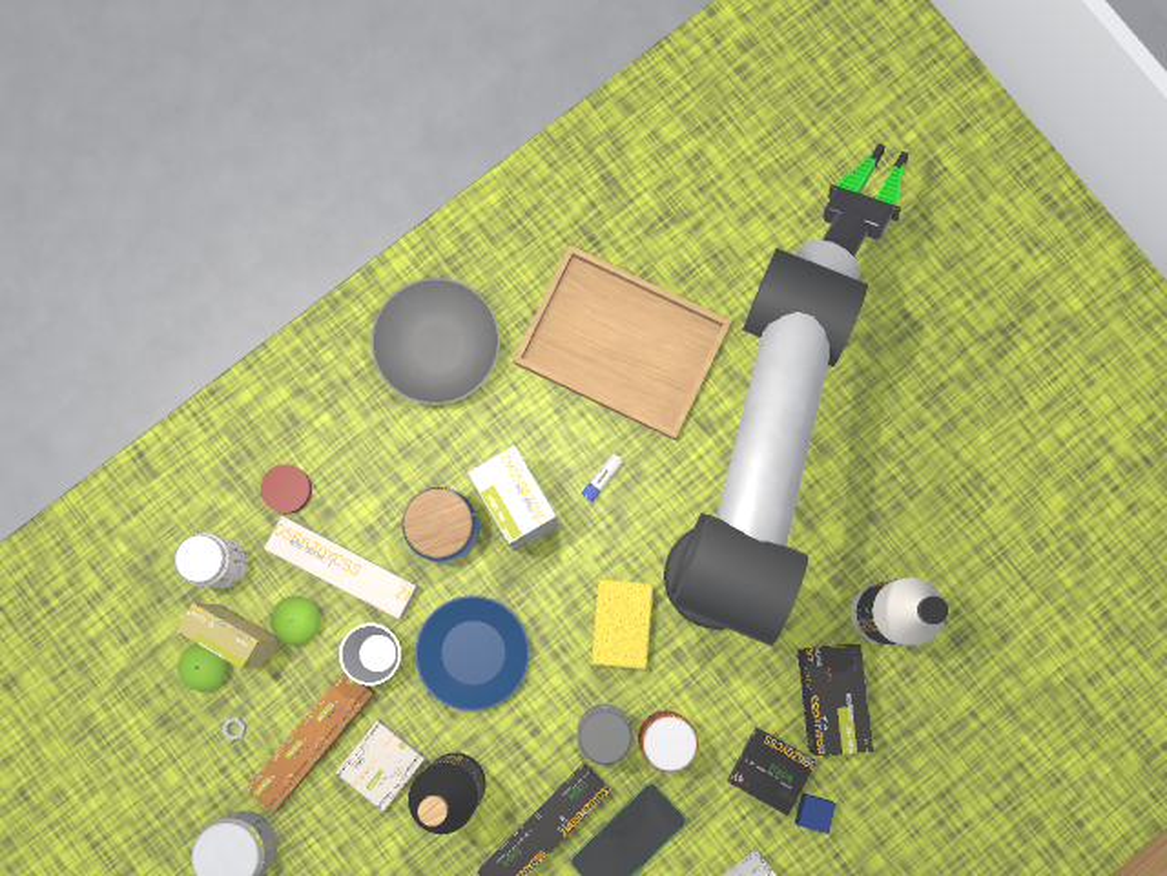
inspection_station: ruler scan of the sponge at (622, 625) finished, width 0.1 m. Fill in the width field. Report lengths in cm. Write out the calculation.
True size = 10.0 cm (as stated)
There's nothing to calculate: the width is 10.0 cm.
